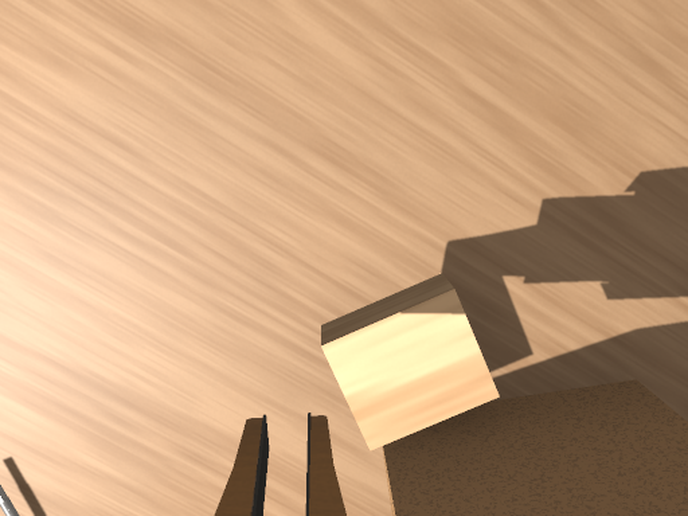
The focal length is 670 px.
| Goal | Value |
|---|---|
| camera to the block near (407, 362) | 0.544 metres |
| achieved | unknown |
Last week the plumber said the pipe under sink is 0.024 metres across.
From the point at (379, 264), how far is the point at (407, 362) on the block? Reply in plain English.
The distance is about 0.031 metres.
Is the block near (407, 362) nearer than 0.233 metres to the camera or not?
yes
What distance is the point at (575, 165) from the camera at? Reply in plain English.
That's 0.194 metres.
